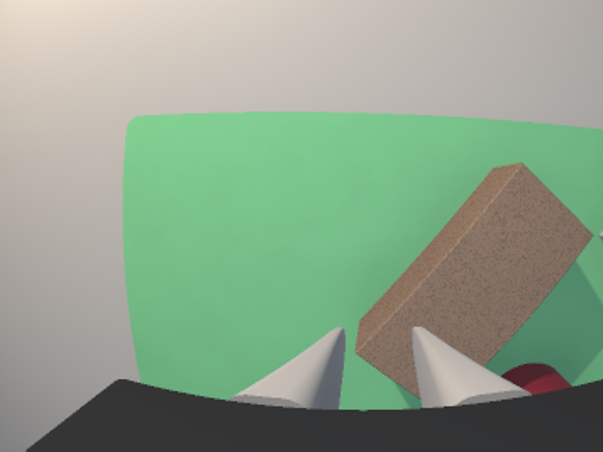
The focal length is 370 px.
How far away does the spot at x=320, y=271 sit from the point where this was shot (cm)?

23.6 cm

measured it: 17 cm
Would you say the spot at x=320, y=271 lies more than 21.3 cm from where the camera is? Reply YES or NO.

NO

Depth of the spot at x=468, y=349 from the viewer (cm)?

12.4 cm

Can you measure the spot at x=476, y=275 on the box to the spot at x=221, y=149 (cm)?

12.9 cm

